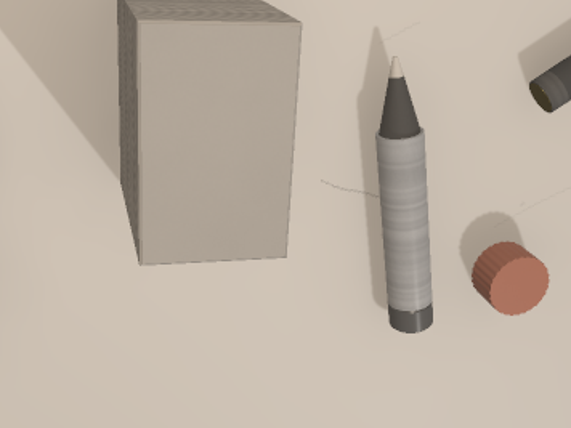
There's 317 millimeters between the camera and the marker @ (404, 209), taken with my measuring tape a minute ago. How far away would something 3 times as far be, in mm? That would be 951 millimeters.
